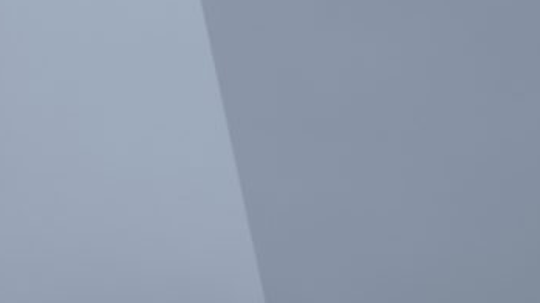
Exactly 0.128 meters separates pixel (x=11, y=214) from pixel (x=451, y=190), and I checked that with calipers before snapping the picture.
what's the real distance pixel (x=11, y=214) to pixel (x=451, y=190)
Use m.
A string stretched from pixel (x=11, y=214) to pixel (x=451, y=190) would measure 0.128 meters.

